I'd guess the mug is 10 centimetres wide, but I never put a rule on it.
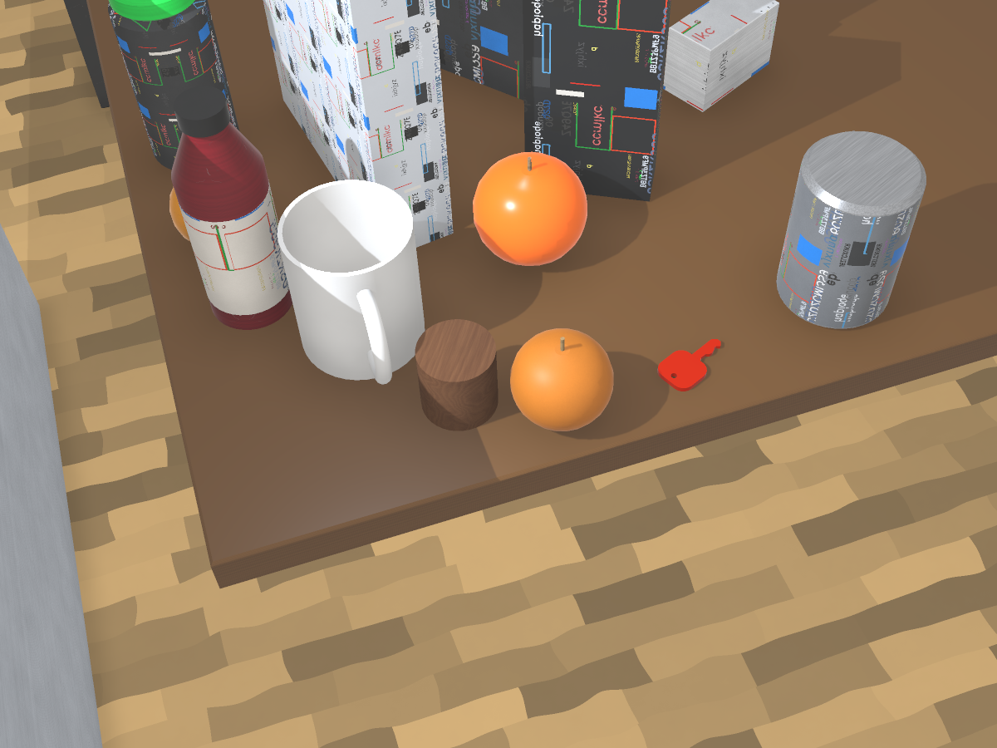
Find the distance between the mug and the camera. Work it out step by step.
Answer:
Physical size ≈ 7.8 cm
Edges: (290, 290), (419, 276)
Apparent size = √((419 - 290)² + (290 - 276)²) = 130 px
Focal length ≈ 1250 px
Depth = focal length · physical size / apparent size = 1250 · 7.8 / 130 = 75.0 cm
